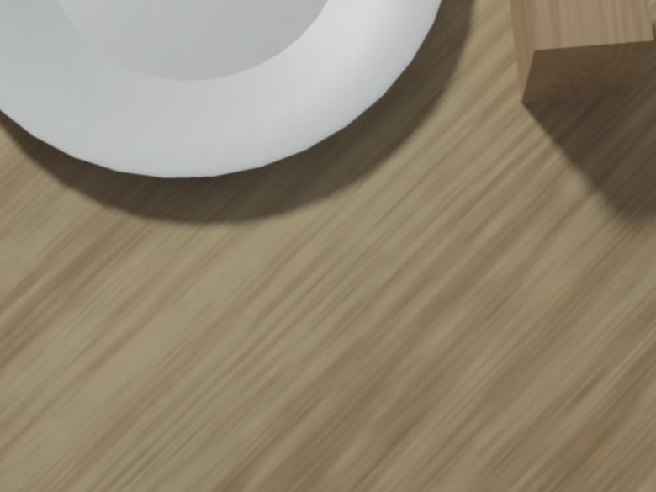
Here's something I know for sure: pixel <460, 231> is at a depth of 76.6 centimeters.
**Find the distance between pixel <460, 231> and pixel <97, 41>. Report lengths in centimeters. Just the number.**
23.9

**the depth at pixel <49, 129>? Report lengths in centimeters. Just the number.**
77

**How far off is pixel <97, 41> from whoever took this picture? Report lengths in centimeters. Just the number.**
80.1

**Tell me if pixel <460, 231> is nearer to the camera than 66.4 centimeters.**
no

